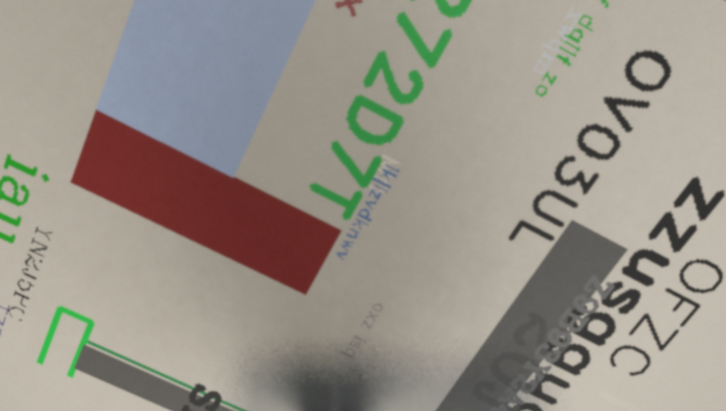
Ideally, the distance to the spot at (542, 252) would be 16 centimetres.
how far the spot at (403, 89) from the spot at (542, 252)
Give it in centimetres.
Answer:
Approx. 4 centimetres
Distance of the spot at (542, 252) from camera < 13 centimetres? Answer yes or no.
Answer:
Yes
